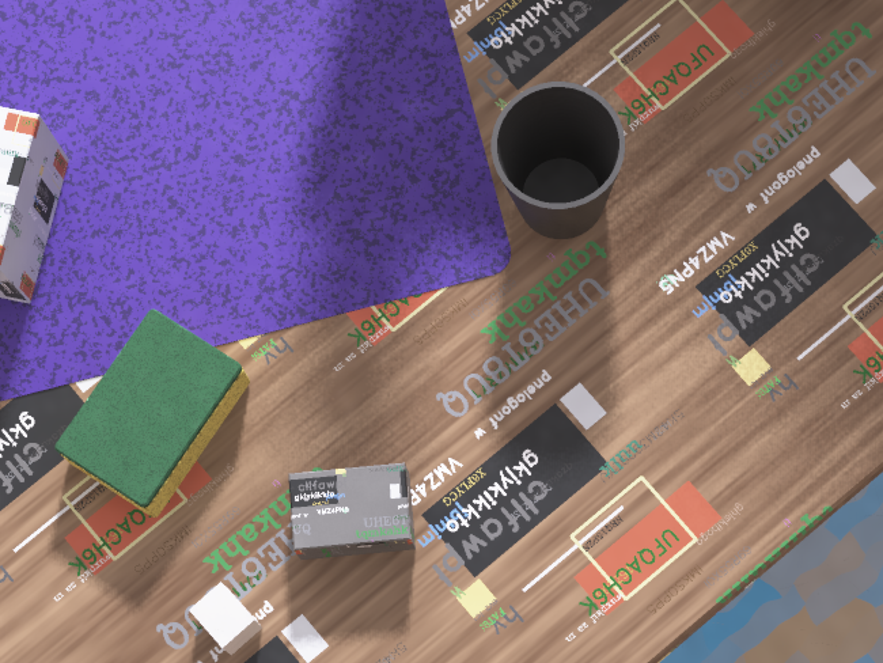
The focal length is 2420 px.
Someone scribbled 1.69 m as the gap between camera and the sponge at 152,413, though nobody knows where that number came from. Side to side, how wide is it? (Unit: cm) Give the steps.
Distance ≈ 128.8 cm
Edges: (103, 377), (205, 447)
Span in pixels = √((205 − 103)² + (447 − 377)²) = 124 px
Actual span = distance × span in pixels ÷ focal length = 128.8 × 124 ÷ 2420 = 6.6 cm
